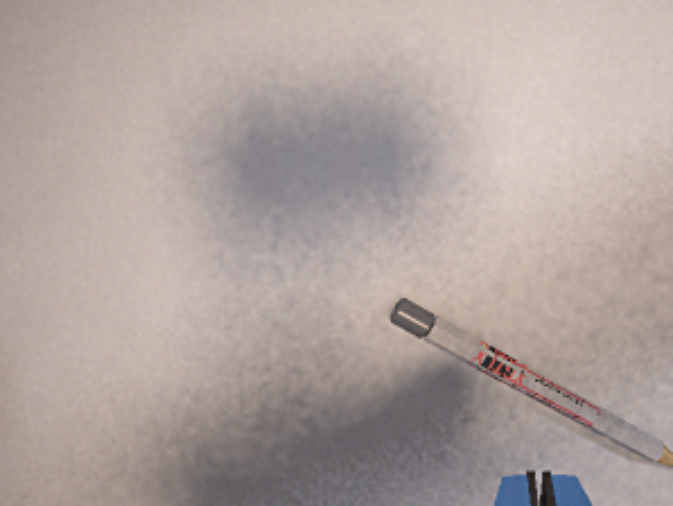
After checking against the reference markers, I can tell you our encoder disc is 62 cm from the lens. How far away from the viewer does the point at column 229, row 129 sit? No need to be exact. 16 cm
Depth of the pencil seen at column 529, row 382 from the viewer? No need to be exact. 15 cm
